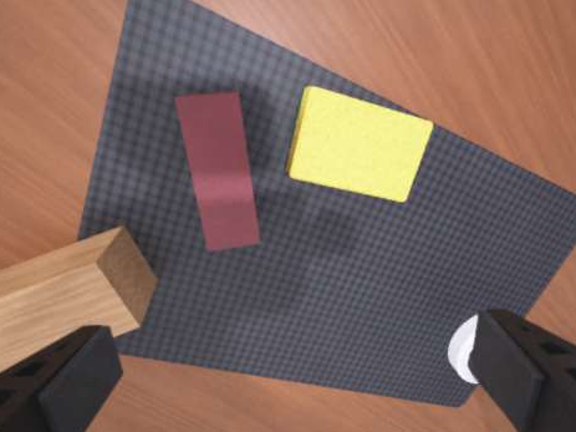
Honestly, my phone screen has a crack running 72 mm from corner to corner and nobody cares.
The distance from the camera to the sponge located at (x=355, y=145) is 249 mm.
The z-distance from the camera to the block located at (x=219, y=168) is 227 mm.
